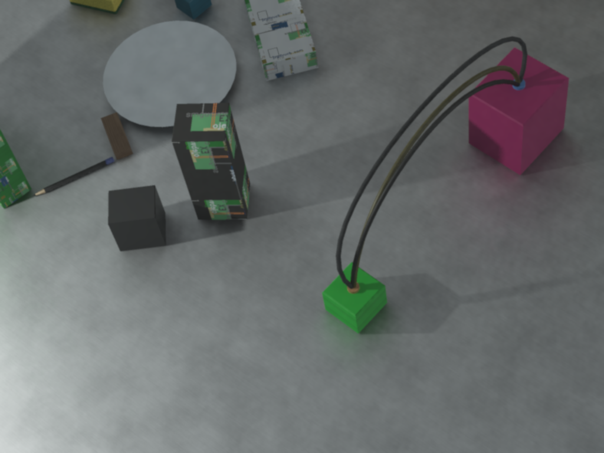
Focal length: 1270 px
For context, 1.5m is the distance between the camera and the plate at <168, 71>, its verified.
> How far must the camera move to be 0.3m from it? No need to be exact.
1.2m
